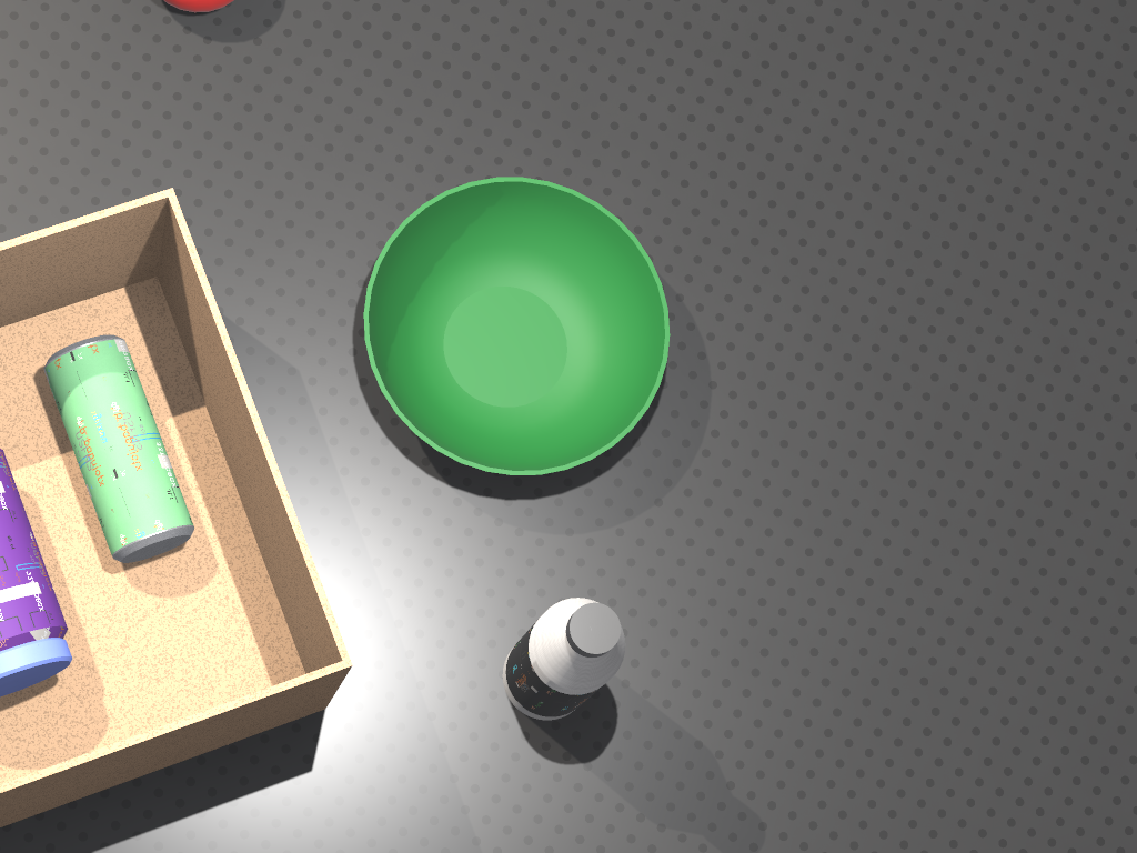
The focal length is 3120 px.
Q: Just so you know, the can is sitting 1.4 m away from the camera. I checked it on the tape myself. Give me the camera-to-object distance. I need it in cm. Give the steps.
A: Depth = 140.0 cm (your figure)
So the depth is 140.0 cm.
